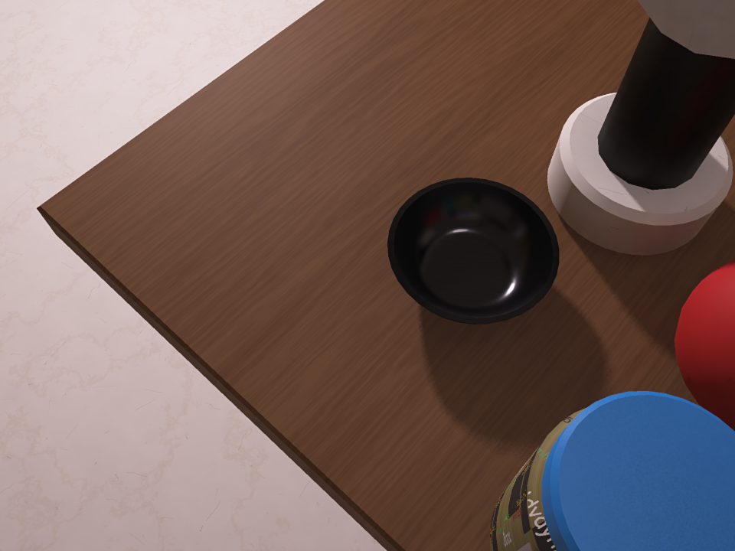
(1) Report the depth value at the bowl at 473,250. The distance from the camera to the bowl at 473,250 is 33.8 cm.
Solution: 33.8 cm
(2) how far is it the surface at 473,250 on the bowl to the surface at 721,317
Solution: 11.7 cm
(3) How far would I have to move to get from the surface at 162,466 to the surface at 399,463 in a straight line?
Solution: 72.7 cm
